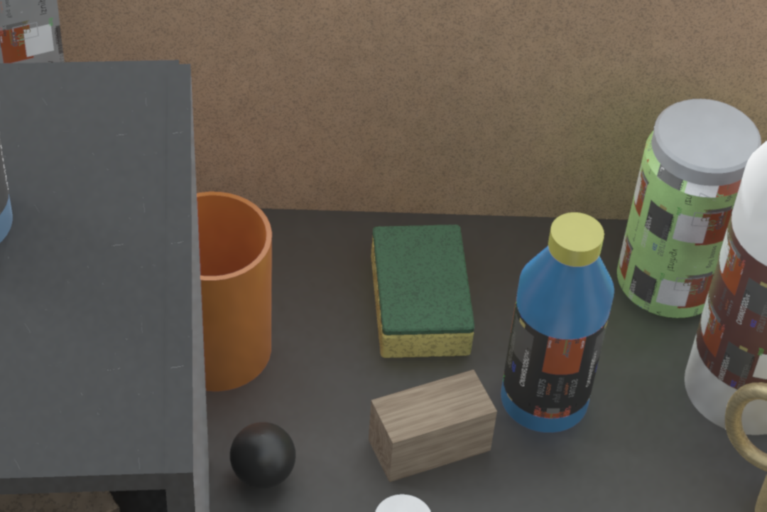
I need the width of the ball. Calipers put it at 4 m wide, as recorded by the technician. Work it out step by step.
4 m can't be right, so I'll go by the picture.
Depth: about 101.7 cm
Edges: (230, 455), (295, 455)
Size in pixels = 295 - 230 = 65 px
Focal length: about 1710 px
True size = depth * size in pixels / focal length = 101.7 * 65 / 1710 = 3.9 cm
